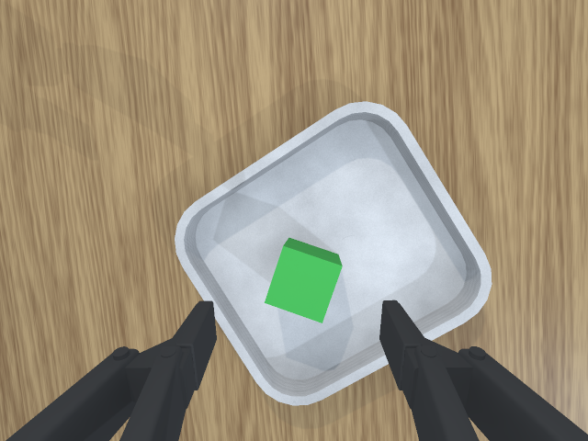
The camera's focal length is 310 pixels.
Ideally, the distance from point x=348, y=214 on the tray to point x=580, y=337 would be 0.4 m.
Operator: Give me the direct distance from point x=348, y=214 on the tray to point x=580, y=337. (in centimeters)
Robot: 18
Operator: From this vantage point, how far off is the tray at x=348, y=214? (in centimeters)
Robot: 21.6
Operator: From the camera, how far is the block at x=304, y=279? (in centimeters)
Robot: 18.5
